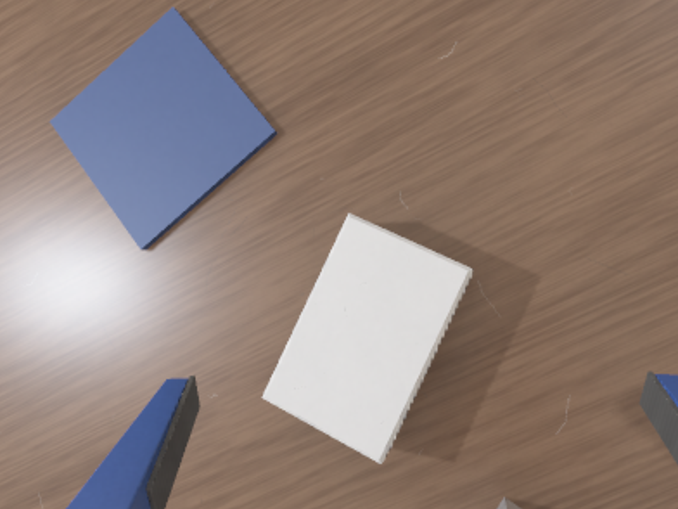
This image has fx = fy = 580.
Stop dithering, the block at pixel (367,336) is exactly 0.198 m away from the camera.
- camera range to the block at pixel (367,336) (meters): 0.198
